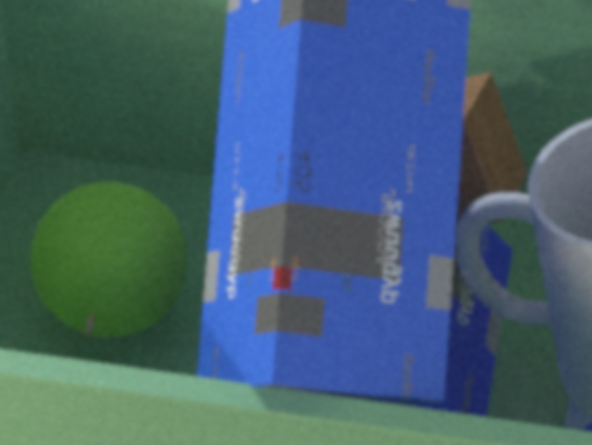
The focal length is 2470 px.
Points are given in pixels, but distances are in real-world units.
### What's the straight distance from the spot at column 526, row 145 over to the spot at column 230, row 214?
23.6 cm.

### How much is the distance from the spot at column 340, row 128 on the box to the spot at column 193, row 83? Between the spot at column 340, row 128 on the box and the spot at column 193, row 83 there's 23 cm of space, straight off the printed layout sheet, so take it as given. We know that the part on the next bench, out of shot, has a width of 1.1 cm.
23 cm.

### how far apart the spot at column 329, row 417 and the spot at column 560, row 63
24.3 cm.

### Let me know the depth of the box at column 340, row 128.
81.6 cm.

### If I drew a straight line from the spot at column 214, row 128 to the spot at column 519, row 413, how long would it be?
18.2 cm.

